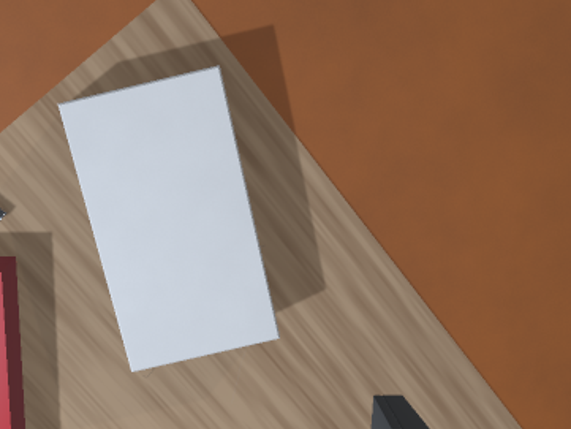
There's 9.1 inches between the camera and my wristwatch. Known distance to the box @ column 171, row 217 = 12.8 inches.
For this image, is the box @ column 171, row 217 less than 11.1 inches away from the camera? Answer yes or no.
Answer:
No.
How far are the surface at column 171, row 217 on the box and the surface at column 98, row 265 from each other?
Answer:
Straight line: 2.3 inches.
